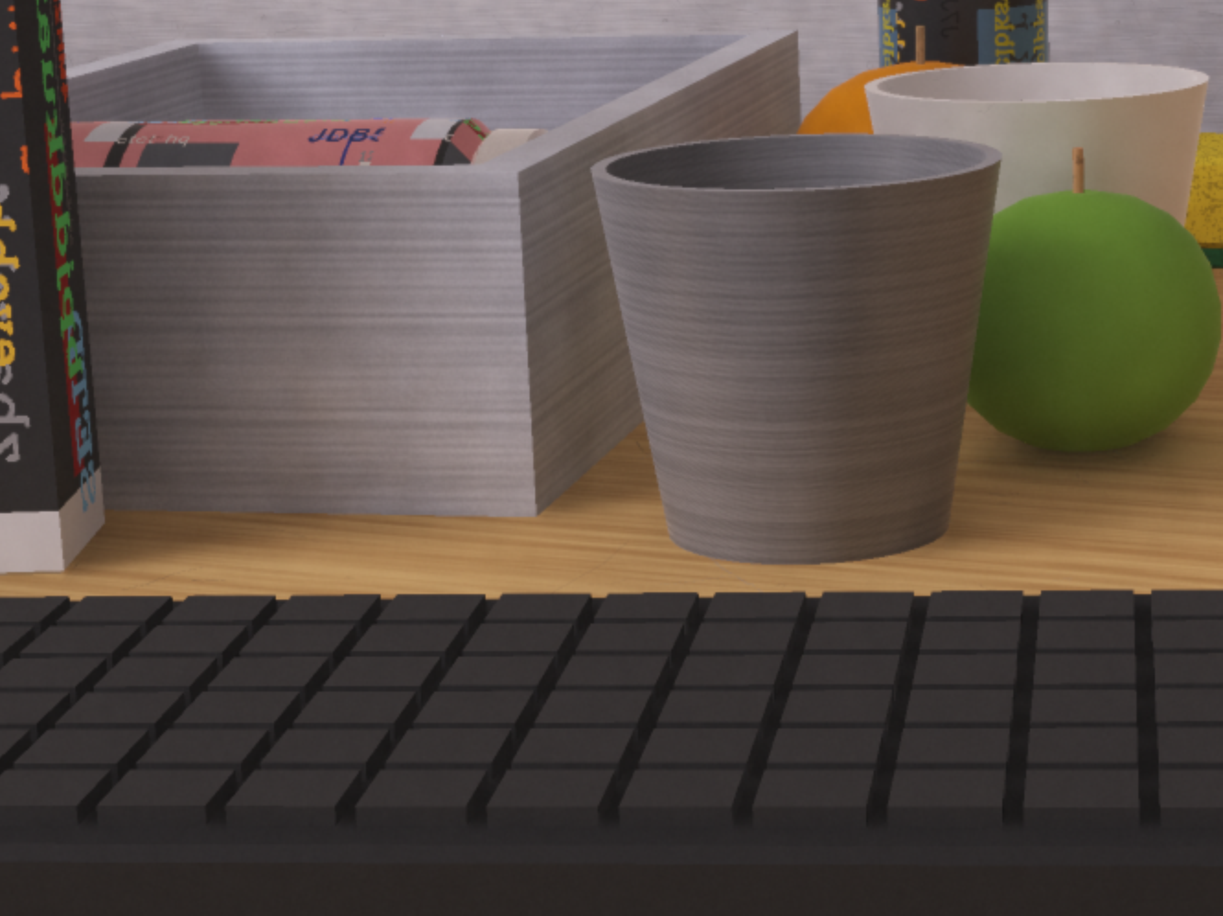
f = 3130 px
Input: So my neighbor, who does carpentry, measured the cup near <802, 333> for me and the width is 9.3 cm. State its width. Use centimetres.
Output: 9.3 cm
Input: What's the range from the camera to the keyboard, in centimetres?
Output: Approximately 61.8 cm
